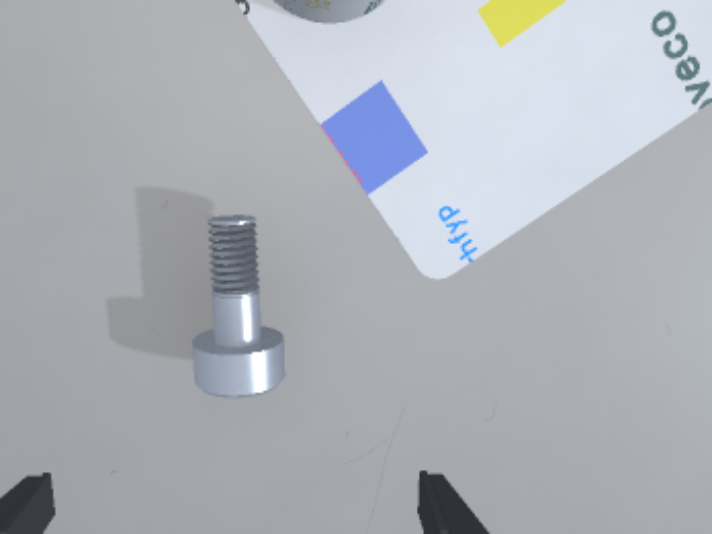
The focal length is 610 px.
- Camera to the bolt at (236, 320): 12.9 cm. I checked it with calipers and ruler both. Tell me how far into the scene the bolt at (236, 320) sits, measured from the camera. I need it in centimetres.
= 12.9
